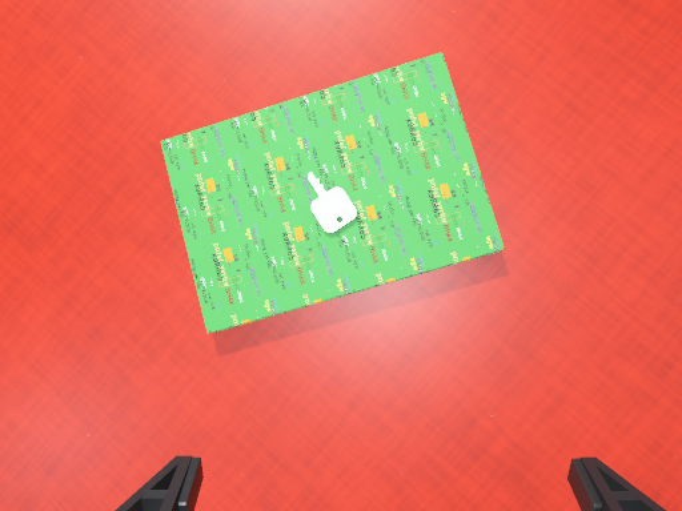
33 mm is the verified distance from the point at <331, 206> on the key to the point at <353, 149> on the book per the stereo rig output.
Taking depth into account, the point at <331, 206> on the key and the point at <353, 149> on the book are 33 mm apart.
